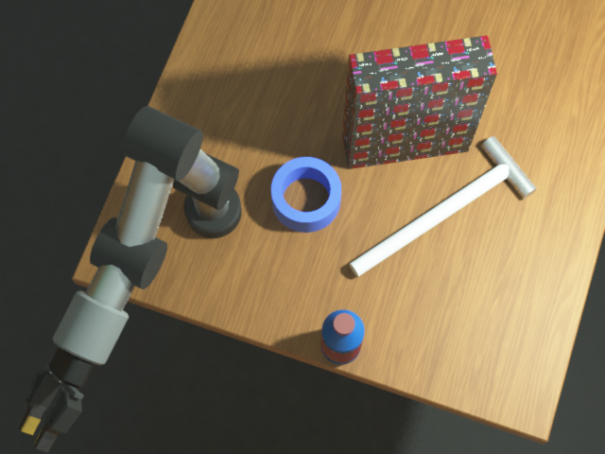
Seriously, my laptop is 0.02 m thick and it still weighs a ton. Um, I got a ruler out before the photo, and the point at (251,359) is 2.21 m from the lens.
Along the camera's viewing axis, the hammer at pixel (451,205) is 1.47 m out.
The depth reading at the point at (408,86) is 1.29 m.
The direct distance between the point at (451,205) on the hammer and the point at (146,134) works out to 0.52 m.
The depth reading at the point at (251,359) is 2.21 m.
